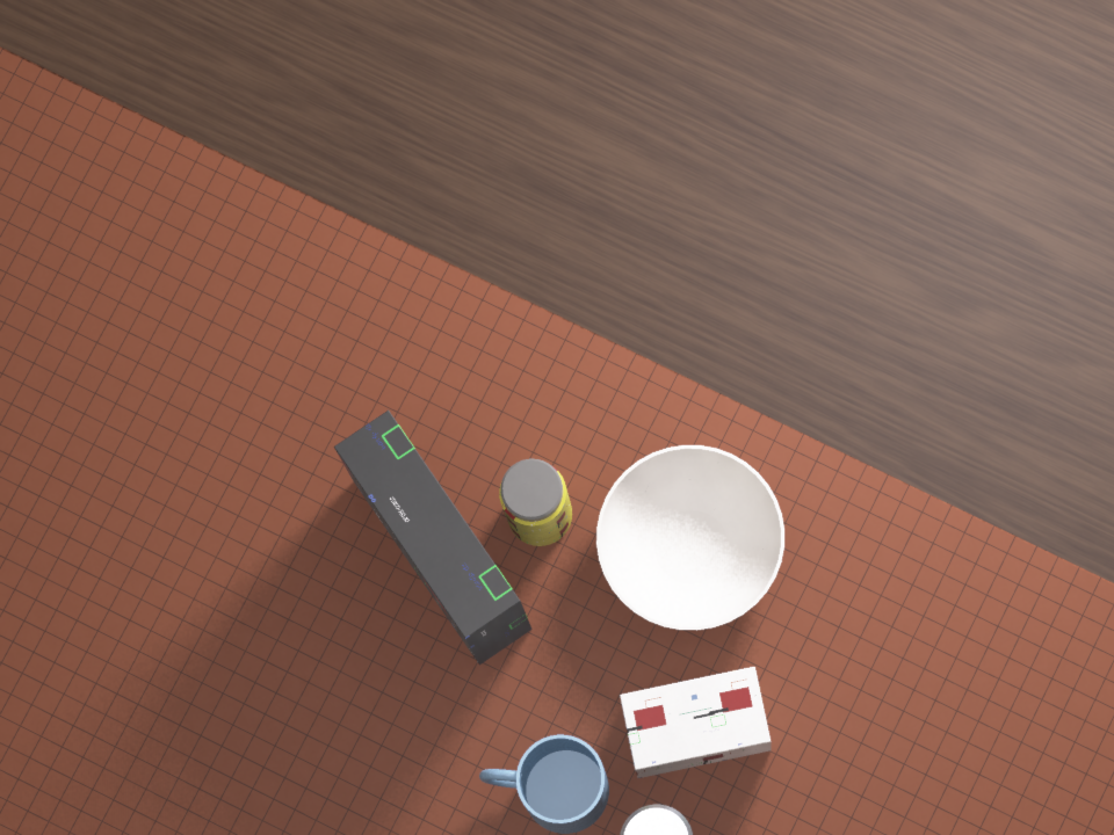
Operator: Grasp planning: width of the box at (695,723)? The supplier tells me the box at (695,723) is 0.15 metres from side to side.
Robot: 0.15 metres.
